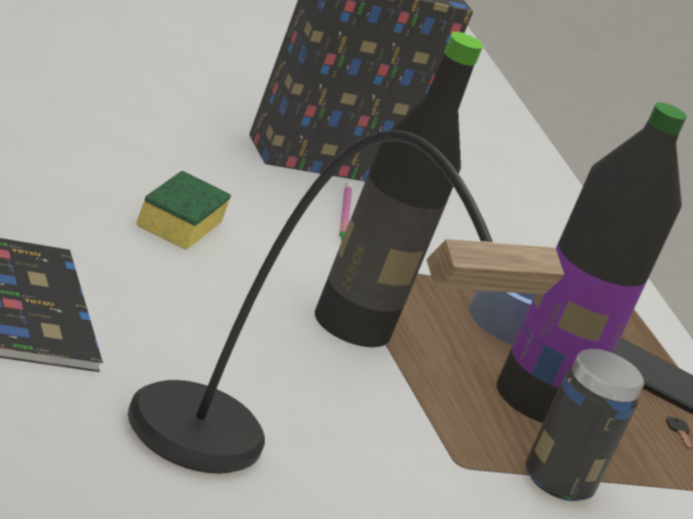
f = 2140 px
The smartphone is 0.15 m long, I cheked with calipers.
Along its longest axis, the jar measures 0.13 m.
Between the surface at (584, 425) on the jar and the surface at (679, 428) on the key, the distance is 0.25 m.
